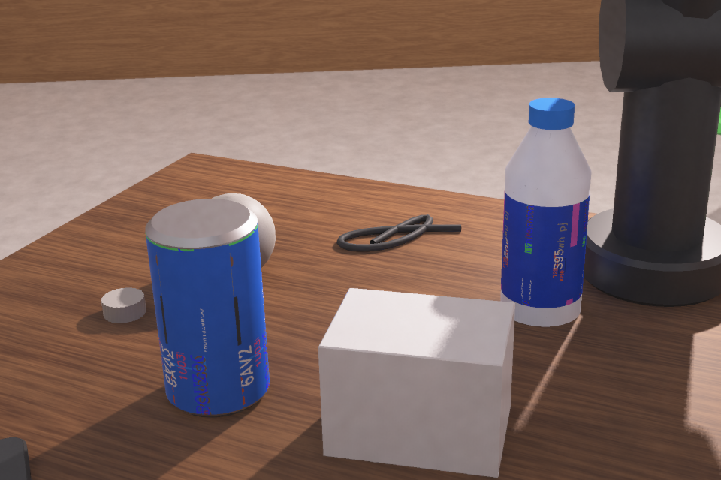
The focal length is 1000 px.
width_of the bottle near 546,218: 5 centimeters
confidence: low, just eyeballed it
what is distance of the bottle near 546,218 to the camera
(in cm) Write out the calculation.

True size ≈ 5.7 cm
Endpoints: (504, 209), (587, 214)
Size in the image = sqrt((587 - 504)^2 + (214 - 209)^2) = 83 px
Depth = focal length * true size / size in the image = 1000 * 5.7 / 83 = 68.7 cm
